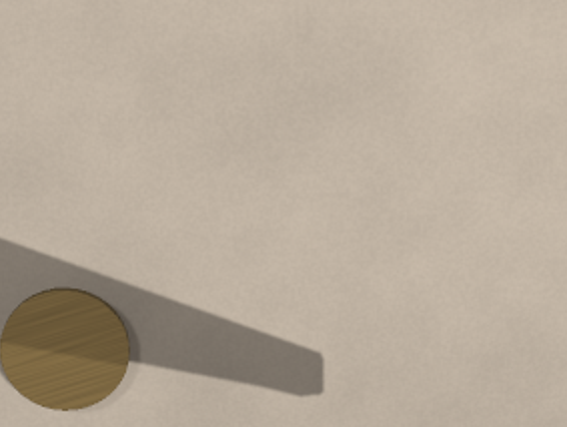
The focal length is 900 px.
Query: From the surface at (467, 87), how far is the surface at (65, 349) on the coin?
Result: 8.9 cm
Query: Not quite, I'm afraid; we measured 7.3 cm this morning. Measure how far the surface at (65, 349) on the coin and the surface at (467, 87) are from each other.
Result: 7.3 cm
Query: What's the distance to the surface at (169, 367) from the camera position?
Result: 14.3 cm
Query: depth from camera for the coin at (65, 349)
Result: 13.8 cm
